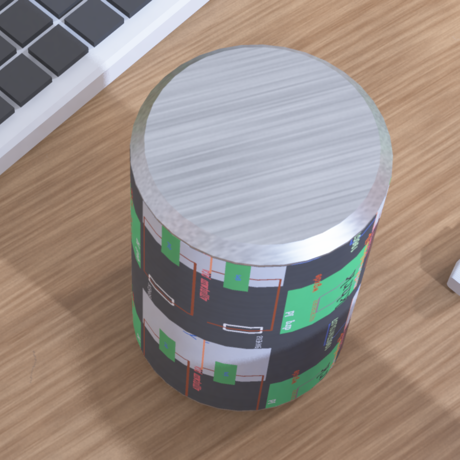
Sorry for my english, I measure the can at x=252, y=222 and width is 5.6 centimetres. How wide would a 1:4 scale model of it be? 1.4 centimetres
